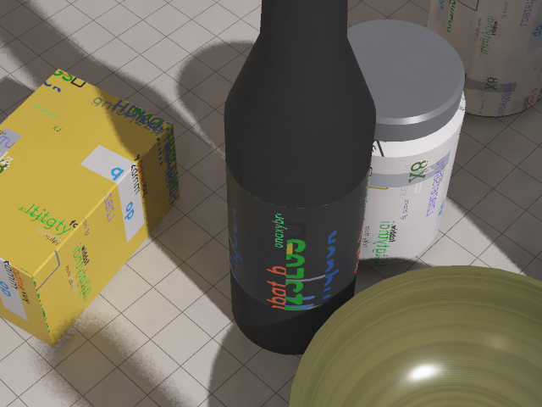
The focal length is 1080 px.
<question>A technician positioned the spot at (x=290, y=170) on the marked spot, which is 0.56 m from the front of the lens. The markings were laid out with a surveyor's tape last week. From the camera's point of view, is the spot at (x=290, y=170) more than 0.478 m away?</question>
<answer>Yes</answer>
